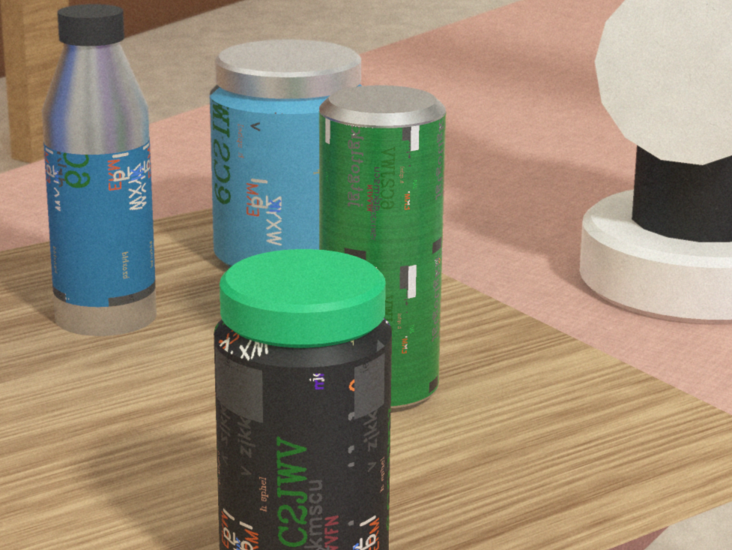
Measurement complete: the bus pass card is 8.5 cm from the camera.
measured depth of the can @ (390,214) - 68.4 cm
